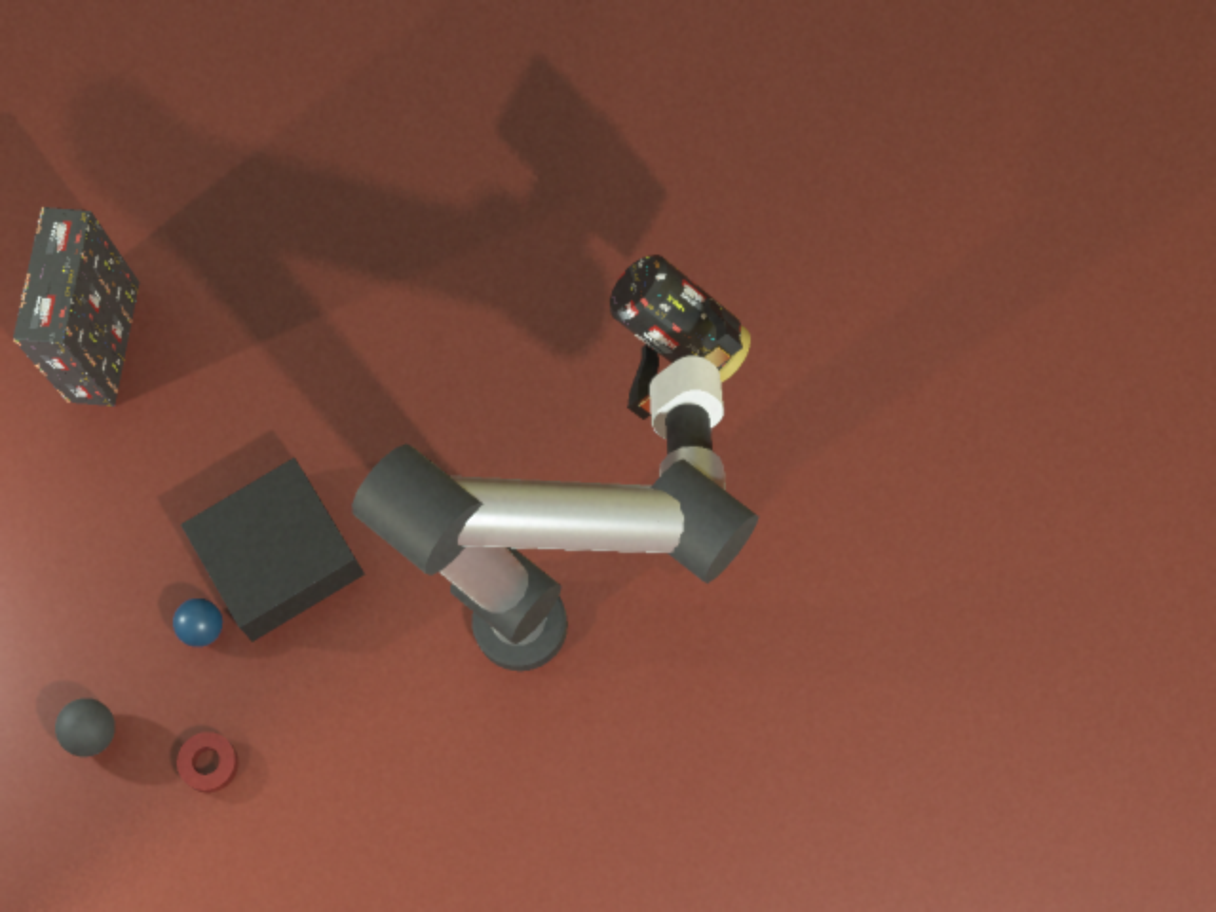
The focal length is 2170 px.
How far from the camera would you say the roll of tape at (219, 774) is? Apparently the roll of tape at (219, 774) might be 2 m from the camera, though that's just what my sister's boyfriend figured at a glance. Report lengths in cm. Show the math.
Actual size ≈ 6.5 cm
Opposite edges: (187, 783), (228, 742)
Size in pixels = sqrt((228 - 187)^2 + (783 - 742)^2) = 58 px
Distance from the camera = focal length * actual size / size in pixels = 2170 * 6.5 / 58 = 243.2 cm
